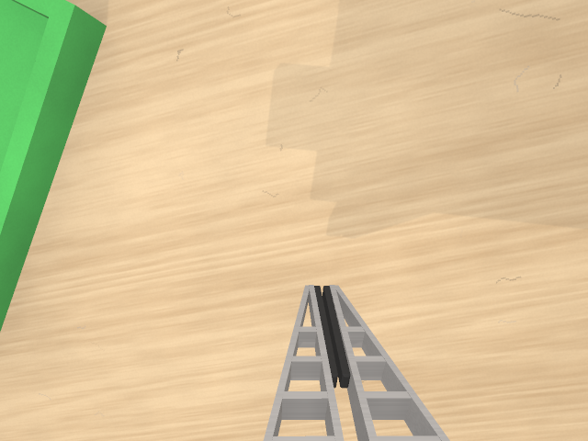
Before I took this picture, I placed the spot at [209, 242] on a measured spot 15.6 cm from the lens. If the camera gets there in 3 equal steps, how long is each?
It works out to 5.2 cm.

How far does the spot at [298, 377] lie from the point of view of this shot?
The camera is 10.2 cm from the spot at [298, 377].

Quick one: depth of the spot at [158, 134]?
That's 14.9 cm.

